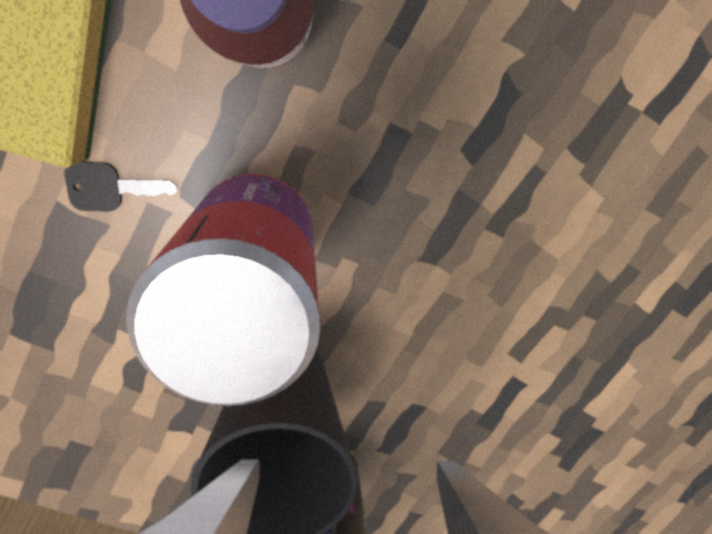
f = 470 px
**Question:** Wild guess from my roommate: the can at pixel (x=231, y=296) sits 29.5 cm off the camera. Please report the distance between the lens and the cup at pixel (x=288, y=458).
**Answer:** 28.1 cm

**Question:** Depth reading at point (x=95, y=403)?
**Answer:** 30.5 cm

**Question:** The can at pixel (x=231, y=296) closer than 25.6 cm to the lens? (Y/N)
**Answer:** Y

